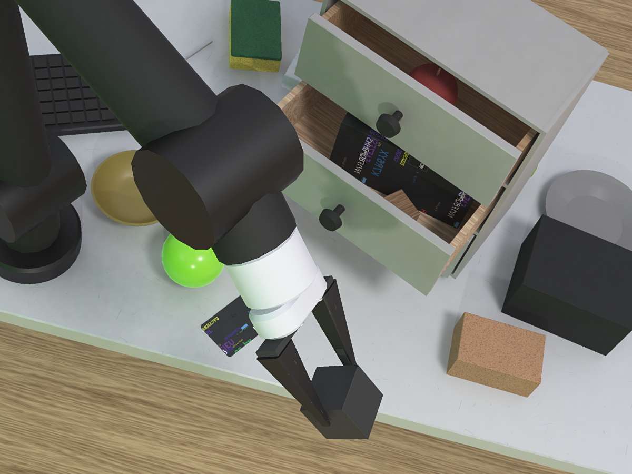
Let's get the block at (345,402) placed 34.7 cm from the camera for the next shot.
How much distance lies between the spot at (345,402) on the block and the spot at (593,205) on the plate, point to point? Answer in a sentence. Taking depth into account, the spot at (345,402) on the block and the spot at (593,205) on the plate are 70.1 cm apart.
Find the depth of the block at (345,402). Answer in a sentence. Measured from the camera, the block at (345,402) is 85.8 cm away.
